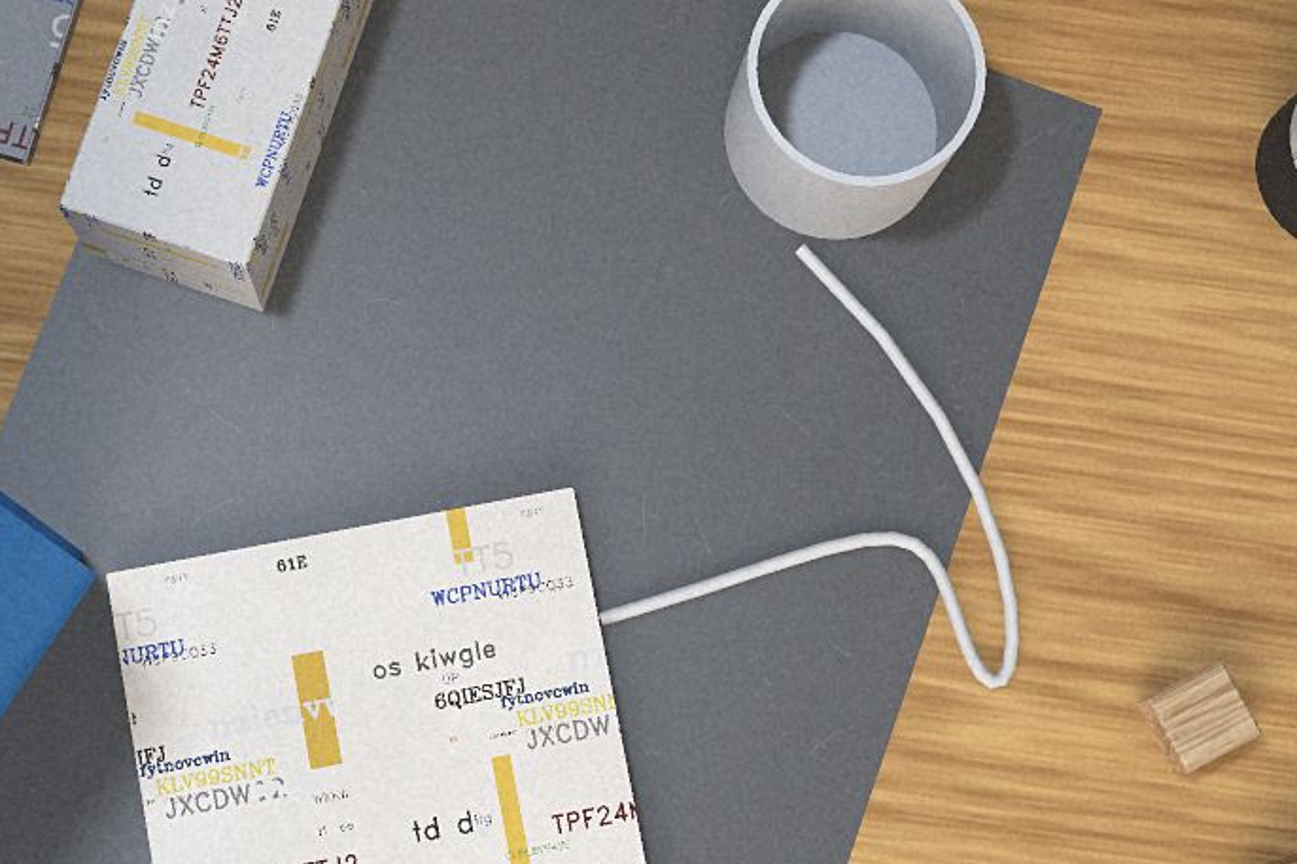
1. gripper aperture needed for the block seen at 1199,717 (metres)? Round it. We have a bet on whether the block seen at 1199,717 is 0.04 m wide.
I'd estimate 0.03 m.
